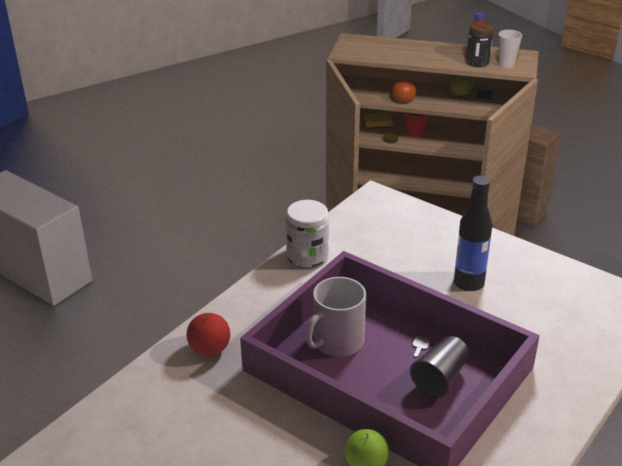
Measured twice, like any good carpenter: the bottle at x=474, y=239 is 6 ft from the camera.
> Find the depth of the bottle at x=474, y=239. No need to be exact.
6 ft.
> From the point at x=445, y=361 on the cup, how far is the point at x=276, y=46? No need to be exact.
13 ft.
